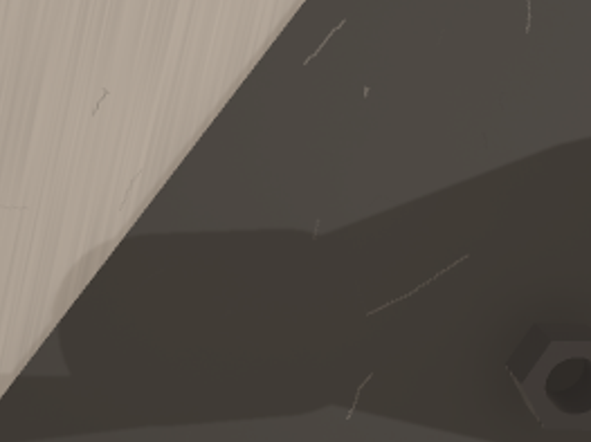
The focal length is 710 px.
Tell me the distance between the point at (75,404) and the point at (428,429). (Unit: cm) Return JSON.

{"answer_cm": 7.9}

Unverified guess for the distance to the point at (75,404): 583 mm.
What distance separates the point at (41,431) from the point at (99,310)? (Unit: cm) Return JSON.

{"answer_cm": 3.2}

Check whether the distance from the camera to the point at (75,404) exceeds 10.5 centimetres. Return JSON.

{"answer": true}

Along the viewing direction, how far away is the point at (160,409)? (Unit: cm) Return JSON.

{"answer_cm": 16.1}

